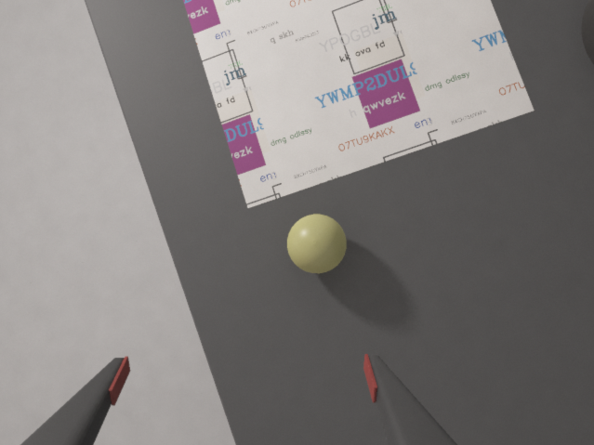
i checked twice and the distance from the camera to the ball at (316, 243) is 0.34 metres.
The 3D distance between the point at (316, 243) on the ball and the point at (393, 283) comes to 0.08 metres.
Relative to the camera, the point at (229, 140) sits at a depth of 0.4 metres.
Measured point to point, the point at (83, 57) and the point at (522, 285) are 1.54 metres apart.
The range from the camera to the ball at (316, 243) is 0.34 metres.
